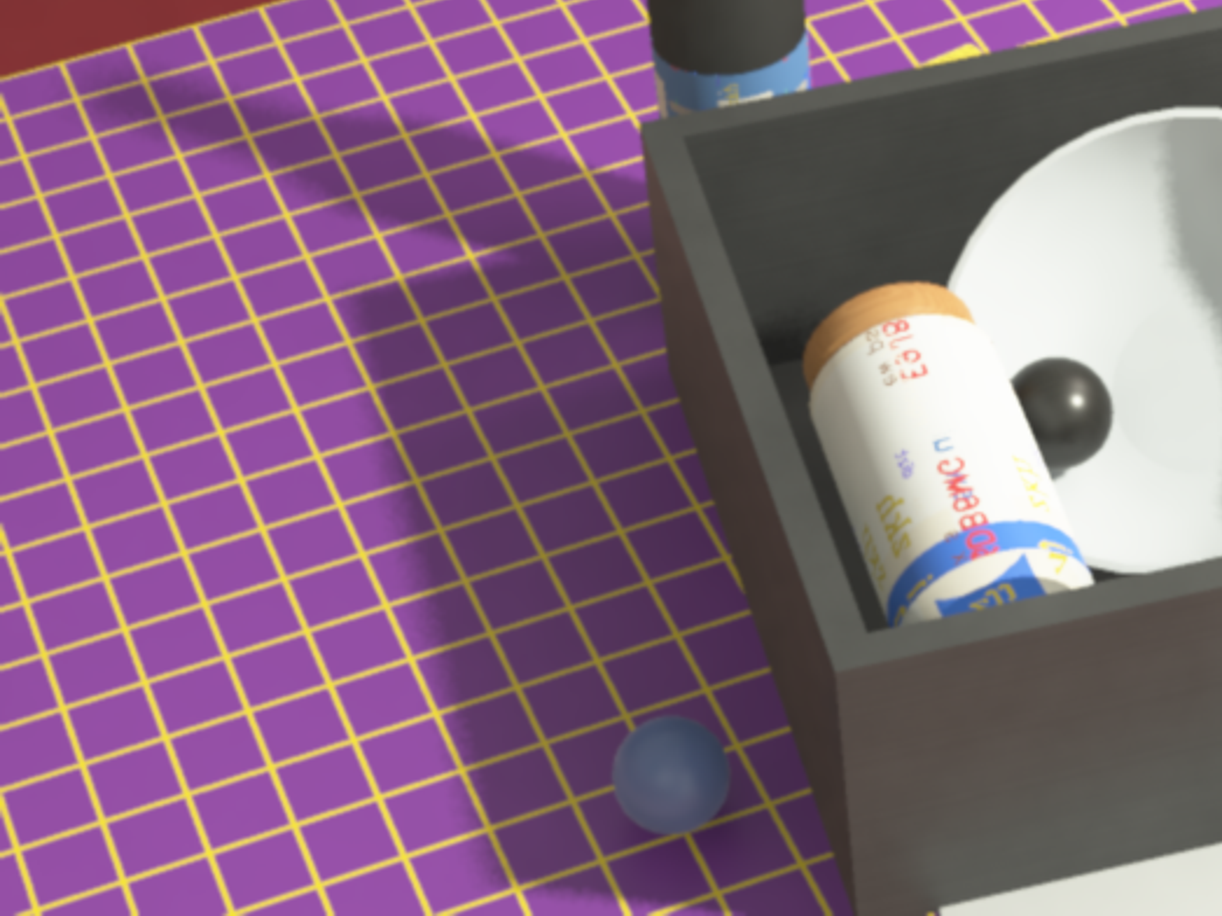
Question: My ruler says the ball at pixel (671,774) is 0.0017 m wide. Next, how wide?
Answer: I think there's been a mix-up: it looks like 0.04 m, not 0.0017 m.

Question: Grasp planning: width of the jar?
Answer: About 0.06 m across.

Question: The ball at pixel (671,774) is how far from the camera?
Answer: It's roughly 1.28 m from the lens.

